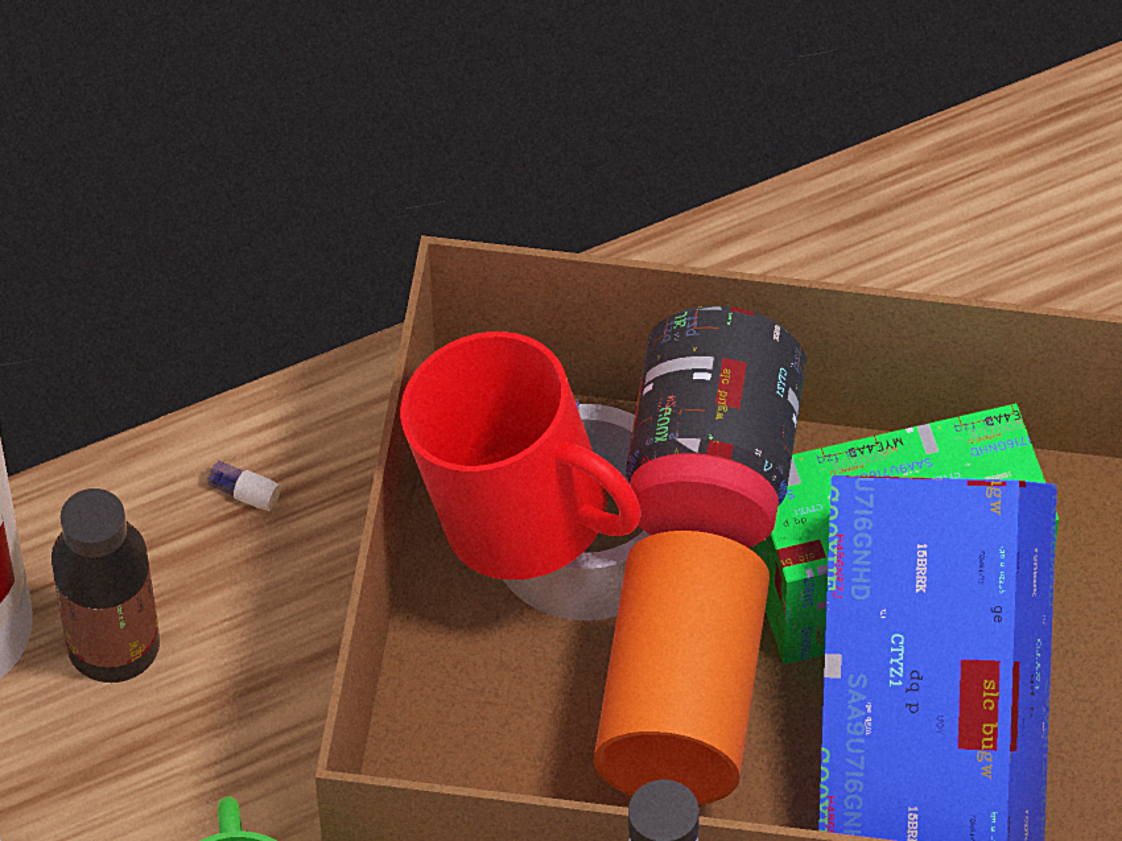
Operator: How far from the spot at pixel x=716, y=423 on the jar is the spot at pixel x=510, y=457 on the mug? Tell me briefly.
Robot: Close to 0.13 meters.
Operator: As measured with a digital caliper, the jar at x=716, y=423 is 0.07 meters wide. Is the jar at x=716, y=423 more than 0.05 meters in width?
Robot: Yes.
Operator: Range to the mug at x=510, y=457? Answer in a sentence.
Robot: That's 2.44 meters.
